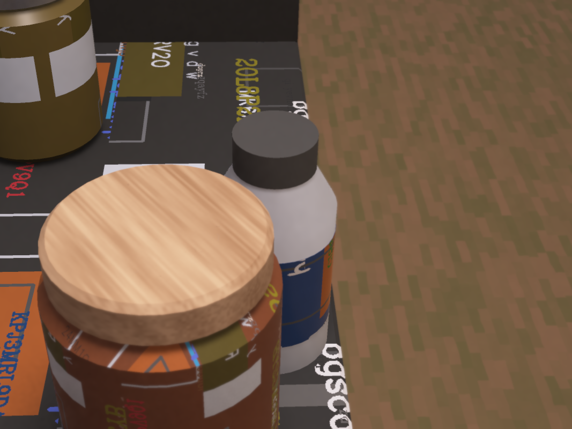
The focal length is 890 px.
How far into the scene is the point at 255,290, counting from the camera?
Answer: 23.9 cm
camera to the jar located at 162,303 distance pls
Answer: 22.4 cm
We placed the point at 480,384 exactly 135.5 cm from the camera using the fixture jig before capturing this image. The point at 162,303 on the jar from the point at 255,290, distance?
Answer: 2.8 cm
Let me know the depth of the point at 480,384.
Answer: 135.5 cm
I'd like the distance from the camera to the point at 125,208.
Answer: 25.4 cm
